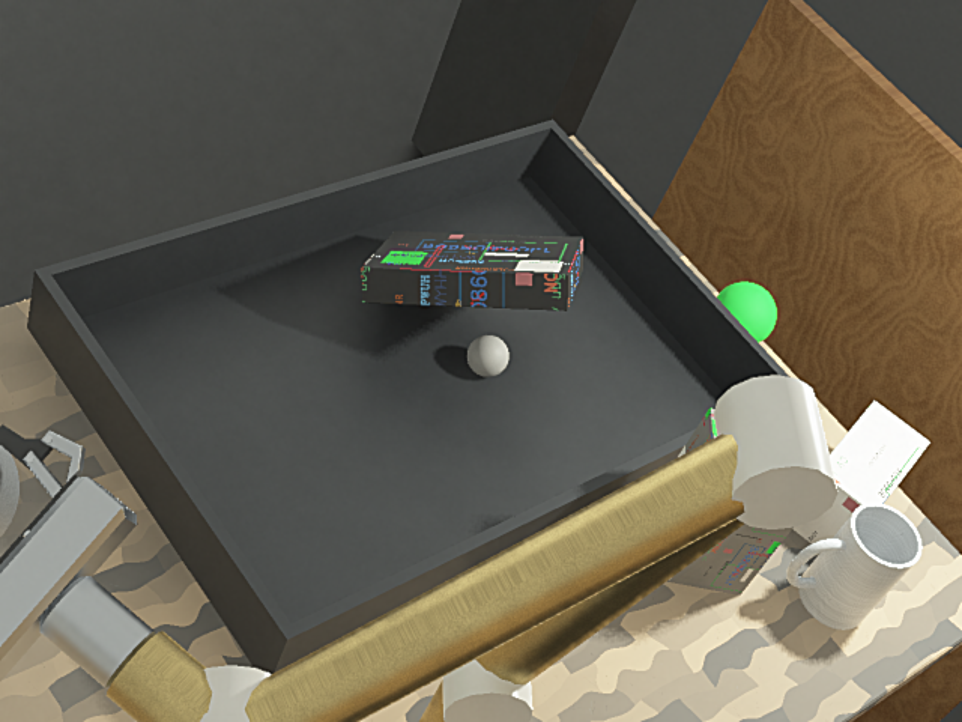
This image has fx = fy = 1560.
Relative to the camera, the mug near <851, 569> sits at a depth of 1.4m.
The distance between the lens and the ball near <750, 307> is 1.6m.
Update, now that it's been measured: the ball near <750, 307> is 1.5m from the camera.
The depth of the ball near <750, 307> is 1.5m.
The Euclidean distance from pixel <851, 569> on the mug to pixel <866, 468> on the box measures 0.1m.
